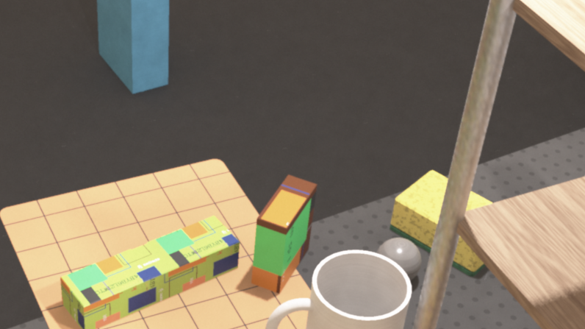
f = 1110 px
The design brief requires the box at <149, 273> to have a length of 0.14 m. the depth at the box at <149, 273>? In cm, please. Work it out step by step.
Real size ≈ 16.6 cm
Edge pixels: (66, 308), (234, 236)
Size in the image = sqrt((234 - 66)^2 + (308 - 236)^2) = 183 px
Distance = focal length * real size / size in the image = 1110 * 16.6 / 183 = 100.7 cm
